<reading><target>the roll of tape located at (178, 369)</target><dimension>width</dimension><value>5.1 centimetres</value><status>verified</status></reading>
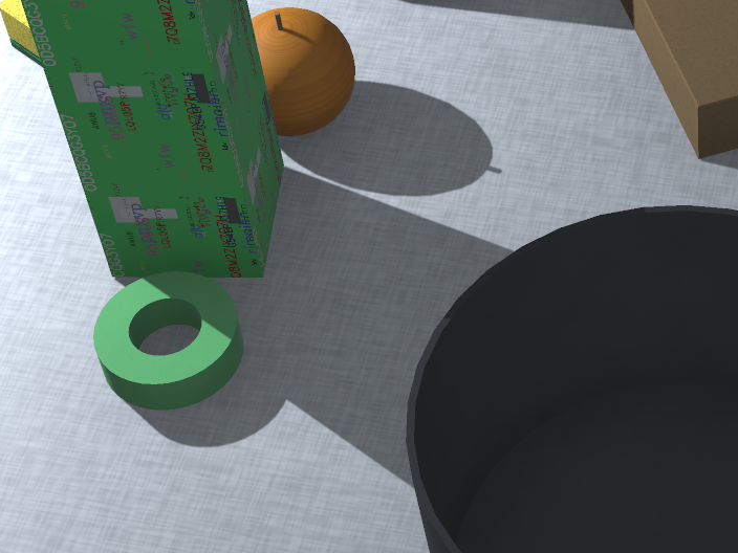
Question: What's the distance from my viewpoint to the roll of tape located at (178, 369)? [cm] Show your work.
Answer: Physical size = 5.1 cm (as stated)
Edges: (100, 364), (237, 316)
Apparent size = √((237 − 100)² + (364 − 316)²) = 145 px
Focal length ≈ 2200 px
Depth = focal length × physical size / apparent size = 2200 × 5.1 / 145 = 77.4 cm
